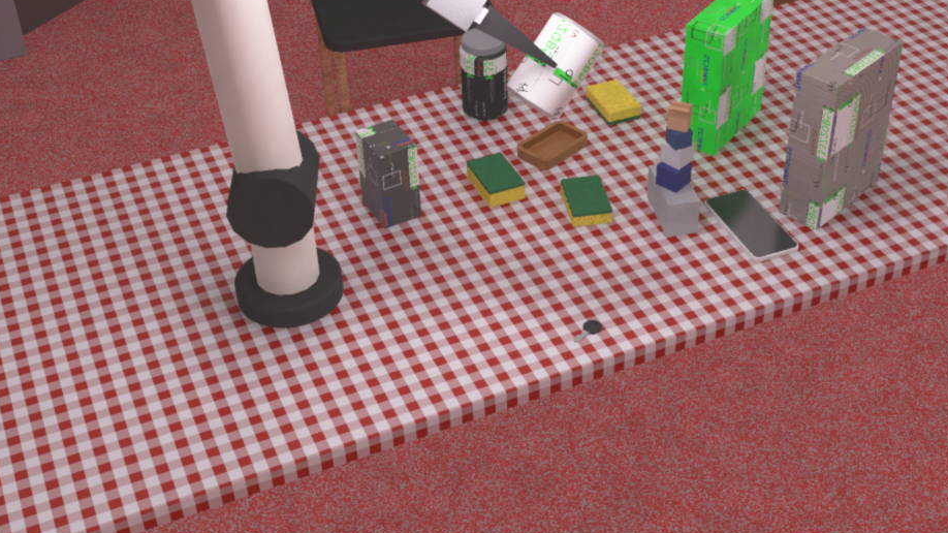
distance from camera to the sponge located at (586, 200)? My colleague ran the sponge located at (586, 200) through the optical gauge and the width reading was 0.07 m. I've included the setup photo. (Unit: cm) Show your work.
Actual size = 7.0 cm (given)
Edges: (565, 203), (607, 198)
Size in the image = sqrt((607 - 565)**2 + (203 - 198)**2) = 42 px
Focal length ~ 1350 px
Depth = focal length * actual size / size in the image = 1350 * 7.0 / 42 = 225.0 cm
